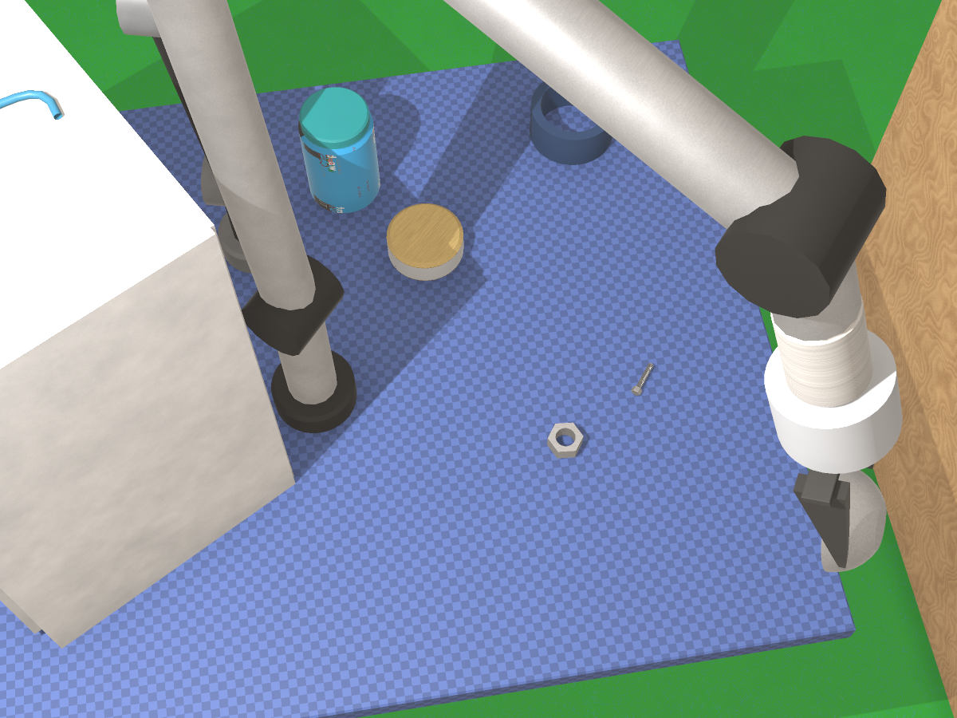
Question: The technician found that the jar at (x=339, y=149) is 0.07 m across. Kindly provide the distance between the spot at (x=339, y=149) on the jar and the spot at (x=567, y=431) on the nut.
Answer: 0.34 m.

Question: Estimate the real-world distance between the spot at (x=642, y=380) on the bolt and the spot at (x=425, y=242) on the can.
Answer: 0.25 m.

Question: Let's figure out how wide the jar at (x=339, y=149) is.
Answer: 0.07 m.

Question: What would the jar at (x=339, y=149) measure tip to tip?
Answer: 0.13 m.

